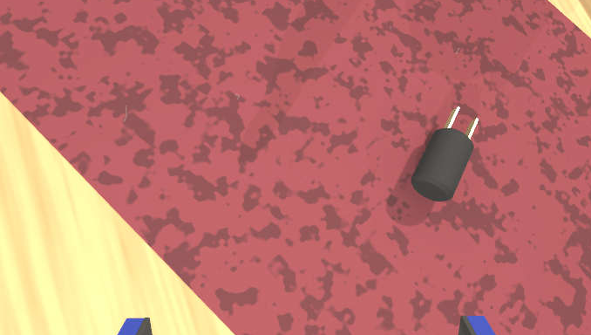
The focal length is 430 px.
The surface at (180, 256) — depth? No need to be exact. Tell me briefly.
Maybe 8 inches.
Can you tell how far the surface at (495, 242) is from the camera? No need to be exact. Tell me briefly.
That's 9 inches.
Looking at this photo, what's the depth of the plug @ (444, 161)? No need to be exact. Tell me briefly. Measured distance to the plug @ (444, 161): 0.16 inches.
It looks closer to 9 inches, so I'd double-check that 0.16 inches.
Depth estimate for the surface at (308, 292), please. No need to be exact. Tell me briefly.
Approximately 8 inches.
